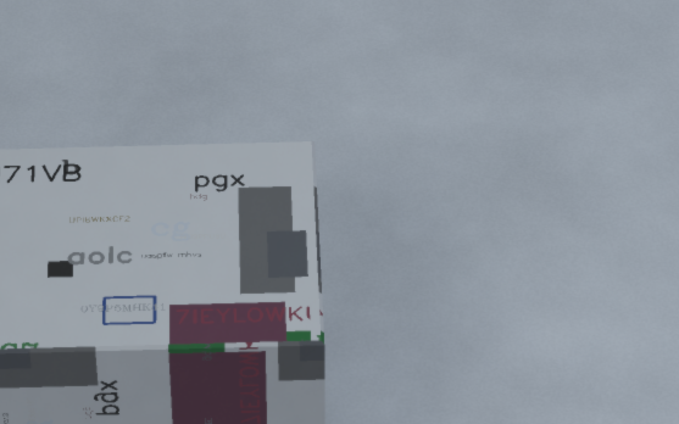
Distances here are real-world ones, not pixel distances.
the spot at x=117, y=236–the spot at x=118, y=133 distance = 12.4 centimetres
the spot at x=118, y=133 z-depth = 86.4 centimetres
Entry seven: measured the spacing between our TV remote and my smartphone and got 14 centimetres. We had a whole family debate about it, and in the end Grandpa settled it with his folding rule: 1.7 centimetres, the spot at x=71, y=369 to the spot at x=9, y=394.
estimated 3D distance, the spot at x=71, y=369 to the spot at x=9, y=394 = 1.7 centimetres
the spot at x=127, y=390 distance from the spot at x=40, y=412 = 2.2 centimetres
